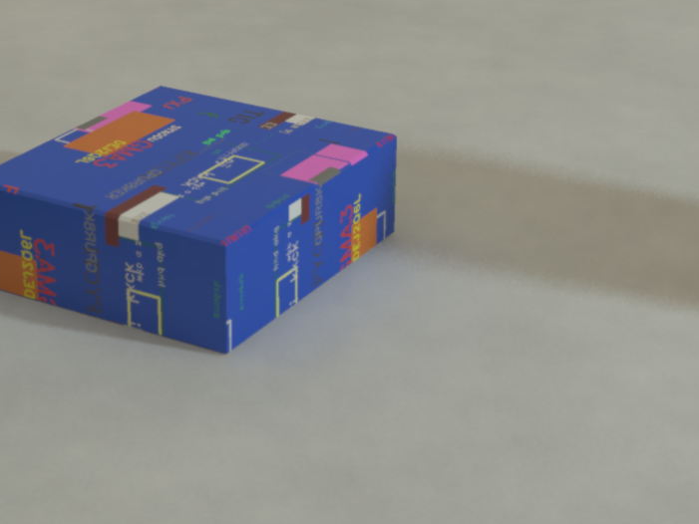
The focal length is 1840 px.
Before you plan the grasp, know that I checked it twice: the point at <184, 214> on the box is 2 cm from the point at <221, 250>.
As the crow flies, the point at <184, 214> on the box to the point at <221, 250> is 2 cm.
